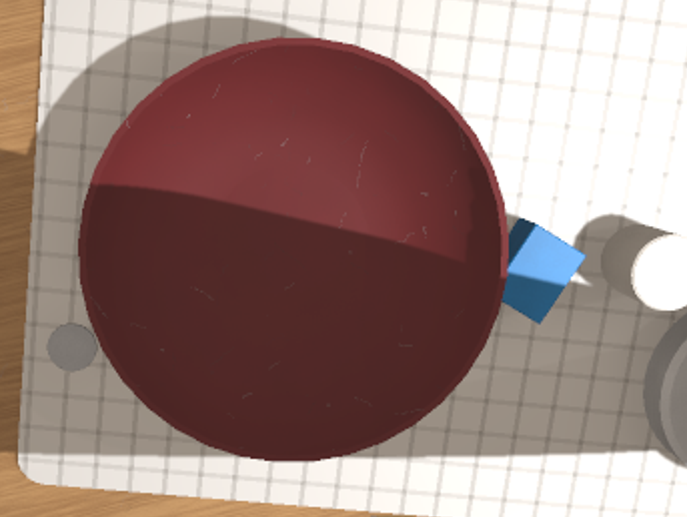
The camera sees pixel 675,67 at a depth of 39.7 cm.
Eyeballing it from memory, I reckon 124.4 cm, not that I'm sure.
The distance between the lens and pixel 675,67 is 39.7 cm.
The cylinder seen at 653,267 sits 37.6 cm from the camera.
